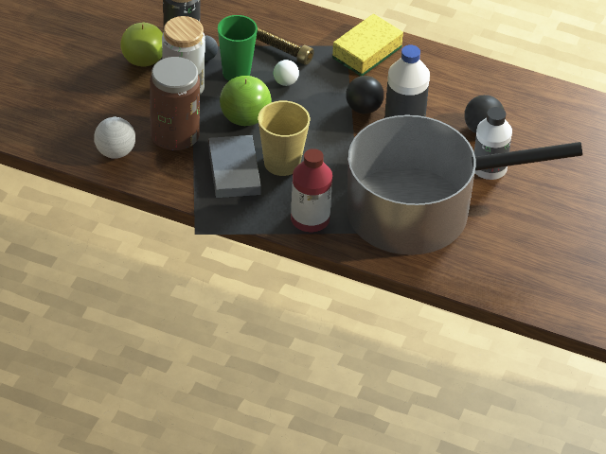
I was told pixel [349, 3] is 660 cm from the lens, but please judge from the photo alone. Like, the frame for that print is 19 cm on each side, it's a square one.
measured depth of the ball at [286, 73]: 409 cm
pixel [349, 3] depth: 536 cm
